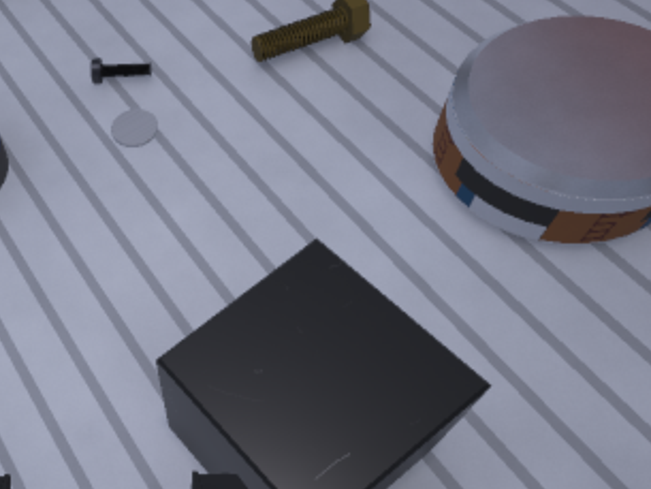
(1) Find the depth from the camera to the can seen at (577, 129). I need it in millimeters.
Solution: 273
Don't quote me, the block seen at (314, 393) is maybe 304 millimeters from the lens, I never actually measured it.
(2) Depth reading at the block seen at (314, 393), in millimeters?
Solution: 180
